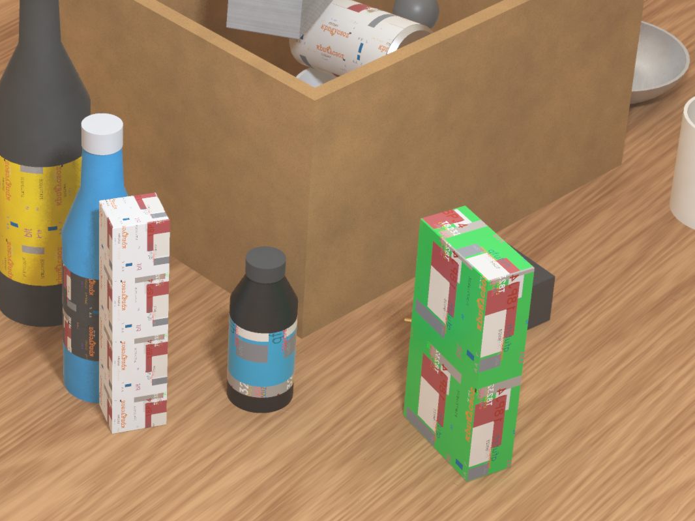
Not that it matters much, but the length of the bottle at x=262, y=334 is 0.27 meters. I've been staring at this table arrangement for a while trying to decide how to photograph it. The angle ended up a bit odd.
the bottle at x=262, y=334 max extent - 0.27 meters
